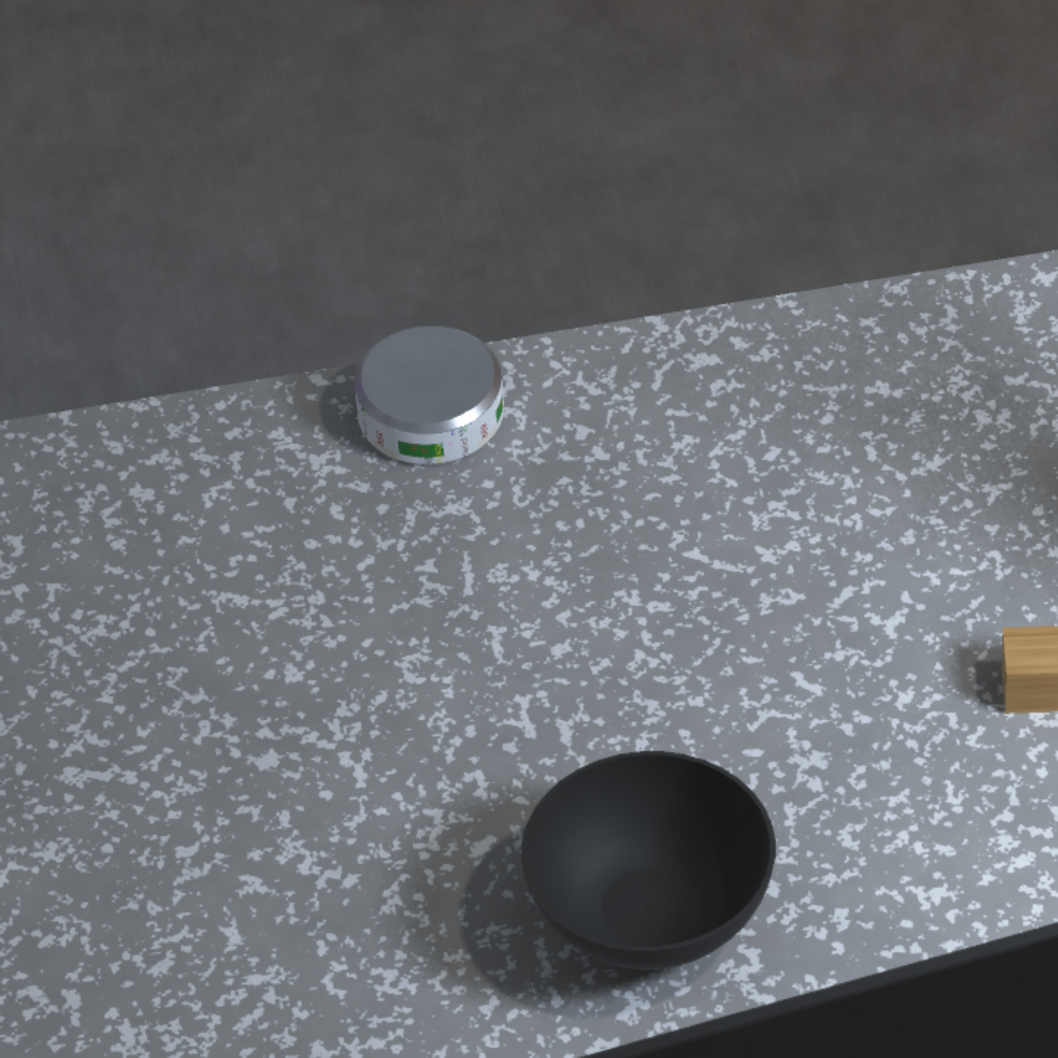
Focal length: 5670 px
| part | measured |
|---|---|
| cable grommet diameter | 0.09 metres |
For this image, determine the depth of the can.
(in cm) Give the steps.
Actual size ≈ 8.4 cm
Edges: (356, 395), (501, 395)
Size in pixels = 501 - 356 = 145 px
Depth = focal length · actual size / size in pixels = 5670 · 8.4 / 145 = 328.5 cm
